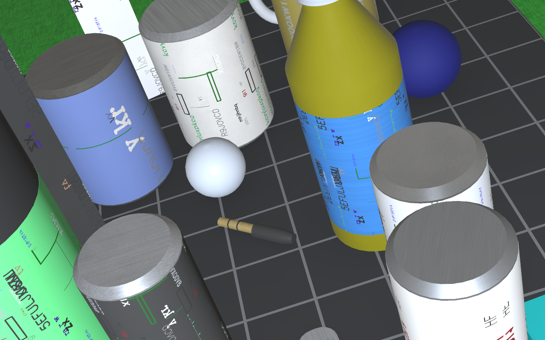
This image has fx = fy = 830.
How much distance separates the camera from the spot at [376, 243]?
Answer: ~0.52 m.
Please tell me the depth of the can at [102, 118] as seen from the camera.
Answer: ~0.57 m.
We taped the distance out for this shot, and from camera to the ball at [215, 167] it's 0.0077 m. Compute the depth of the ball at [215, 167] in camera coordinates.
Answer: Roughly 0.57 m. The 0.0077 m figure must have the wrong number or unit.
